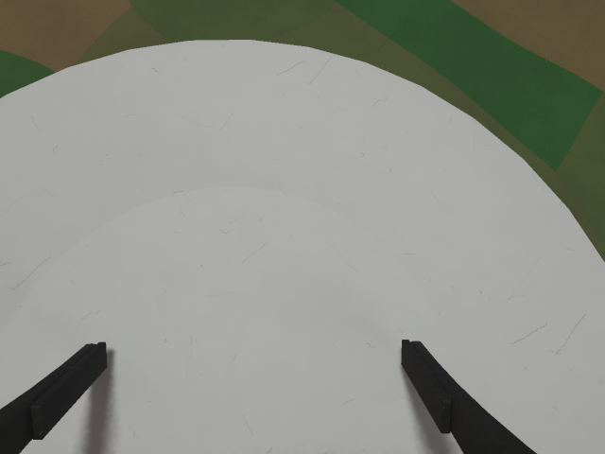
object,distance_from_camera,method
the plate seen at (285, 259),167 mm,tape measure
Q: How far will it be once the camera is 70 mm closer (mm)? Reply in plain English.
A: It works out to 97 mm.
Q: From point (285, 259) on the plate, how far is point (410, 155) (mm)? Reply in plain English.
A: Straight line: 61 mm.
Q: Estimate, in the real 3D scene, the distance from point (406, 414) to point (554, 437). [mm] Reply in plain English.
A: 44 mm
